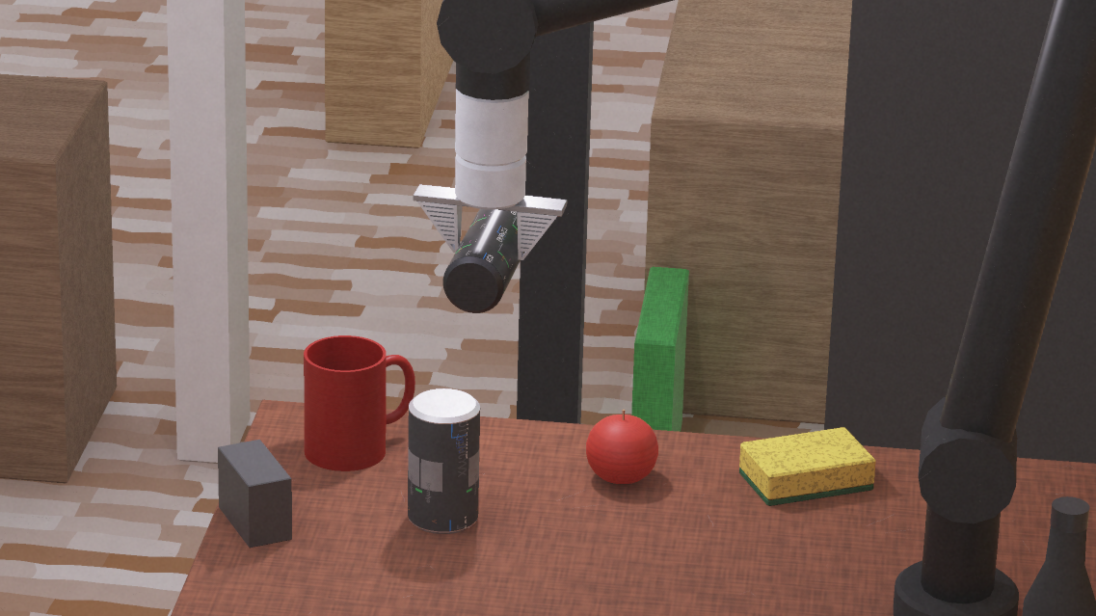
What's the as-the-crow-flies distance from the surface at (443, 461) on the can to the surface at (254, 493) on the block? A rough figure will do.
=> about 18 cm
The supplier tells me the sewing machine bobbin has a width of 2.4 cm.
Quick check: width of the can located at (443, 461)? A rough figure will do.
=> about 6 cm
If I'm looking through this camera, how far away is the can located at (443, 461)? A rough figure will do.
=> about 309 cm
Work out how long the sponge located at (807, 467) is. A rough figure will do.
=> about 12 cm
